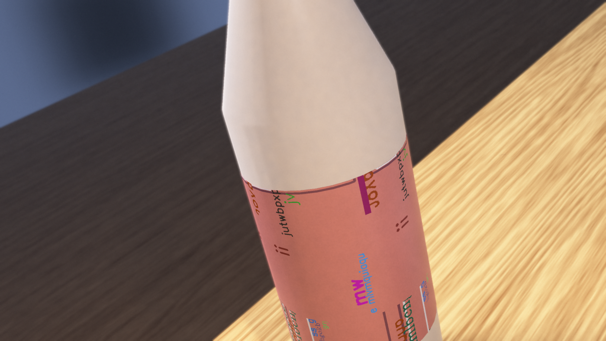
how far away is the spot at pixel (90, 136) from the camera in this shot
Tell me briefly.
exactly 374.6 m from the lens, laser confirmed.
It looks closer to 374.6 centimeters, so I'd double-check that 374.6 m.
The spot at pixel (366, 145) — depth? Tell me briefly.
The camera is 20.2 centimeters from the spot at pixel (366, 145).
